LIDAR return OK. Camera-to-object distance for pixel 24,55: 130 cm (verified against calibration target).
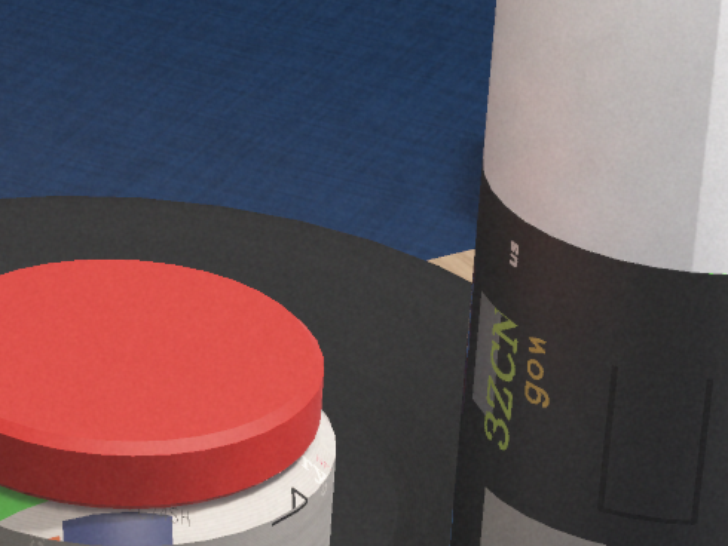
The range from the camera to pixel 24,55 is 130 cm.
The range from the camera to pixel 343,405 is 110.7 cm.
